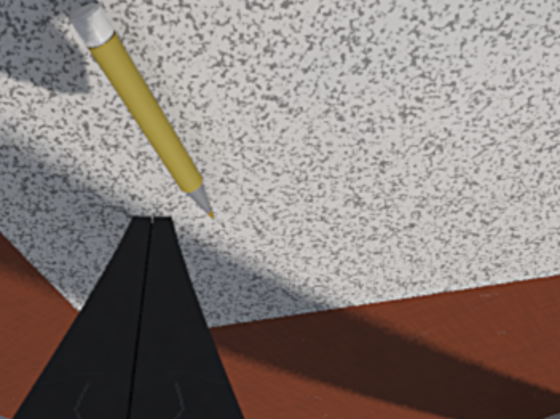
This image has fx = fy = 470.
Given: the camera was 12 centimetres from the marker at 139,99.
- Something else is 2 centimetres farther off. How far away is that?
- 14 centimetres.
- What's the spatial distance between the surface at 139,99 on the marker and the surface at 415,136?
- About 8.4 centimetres.
